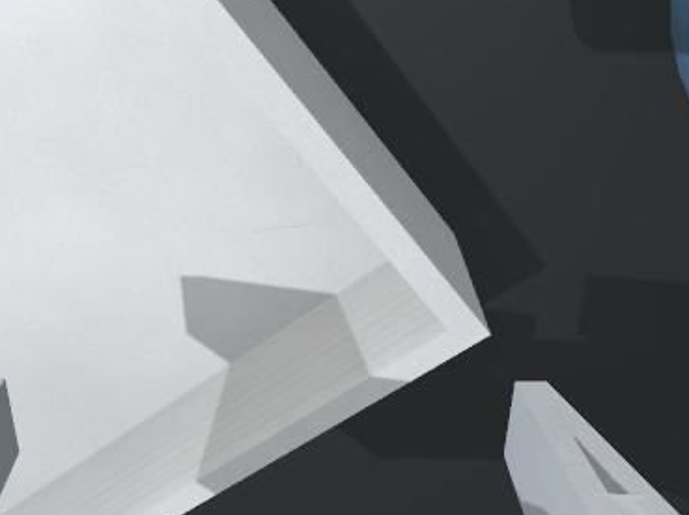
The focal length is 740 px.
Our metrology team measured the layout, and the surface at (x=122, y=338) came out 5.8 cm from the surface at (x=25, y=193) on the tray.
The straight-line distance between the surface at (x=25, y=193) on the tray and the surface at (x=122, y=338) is 5.8 cm.
